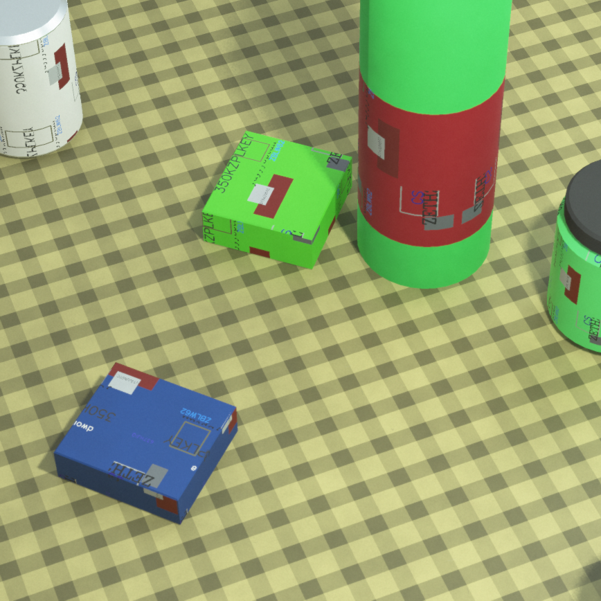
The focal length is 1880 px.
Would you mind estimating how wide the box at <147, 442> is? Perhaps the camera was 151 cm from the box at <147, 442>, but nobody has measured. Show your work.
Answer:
Distance from the camera ≈ 110.9 cm
Endpoints: (80, 415), (214, 468)
Span in pixels = √((214 − 80)² + (468 − 415)²) = 144 px
Physical span = distance from the camera × span in pixels / focal length = 110.9 × 144 / 1880 = 8.5 cm
